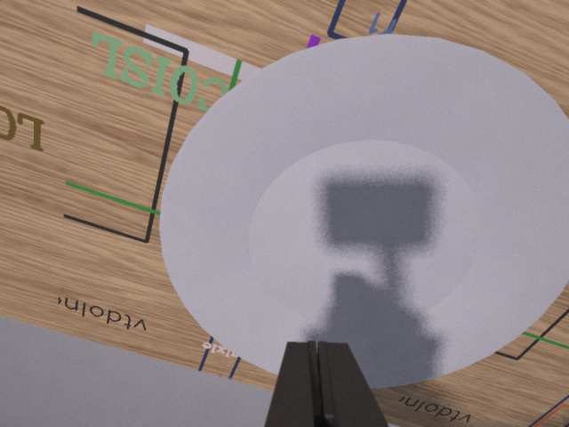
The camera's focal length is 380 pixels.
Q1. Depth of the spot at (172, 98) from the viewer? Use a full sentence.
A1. The distance from the camera to the spot at (172, 98) is 20.9cm.

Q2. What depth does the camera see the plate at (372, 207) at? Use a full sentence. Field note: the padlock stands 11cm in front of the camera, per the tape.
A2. Along the camera's viewing axis, the plate at (372, 207) is 23.2cm out.

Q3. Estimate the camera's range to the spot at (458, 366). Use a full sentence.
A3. The depth of the spot at (458, 366) is 28.2cm.

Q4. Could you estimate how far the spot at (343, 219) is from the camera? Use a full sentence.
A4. The distance from the camera to the spot at (343, 219) is 23.8cm.

